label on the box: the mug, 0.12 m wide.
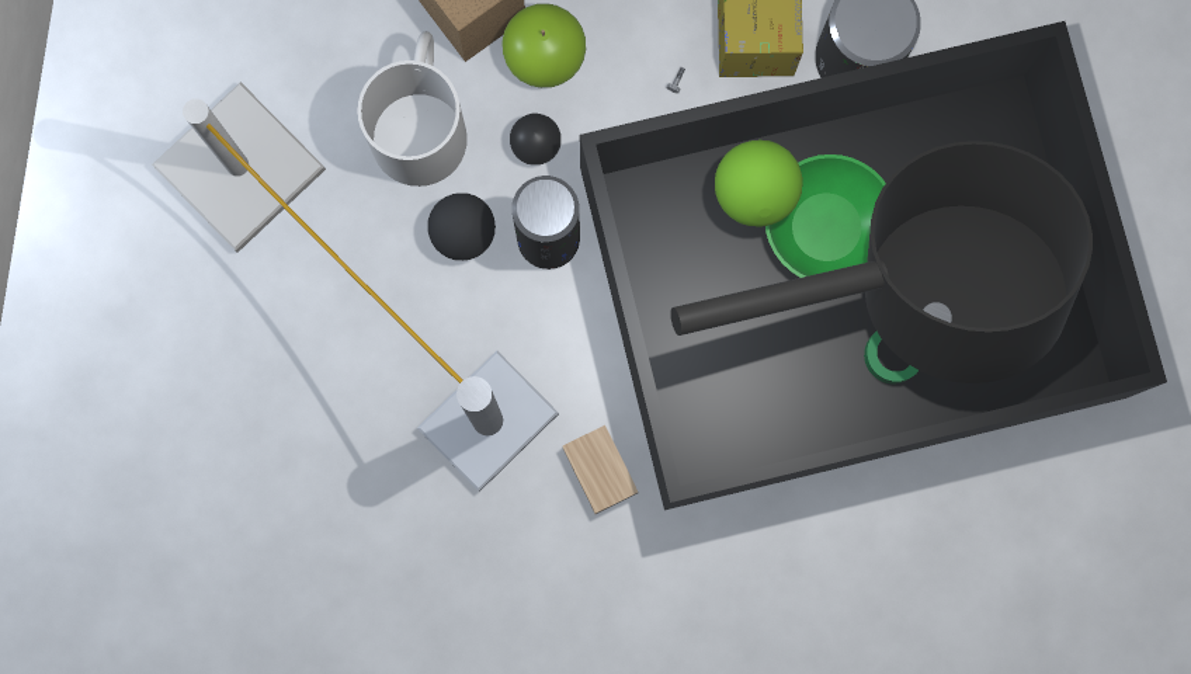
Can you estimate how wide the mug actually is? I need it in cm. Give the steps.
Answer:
Real size: about 12.0 cm, as given
Answer: 12.0 cm
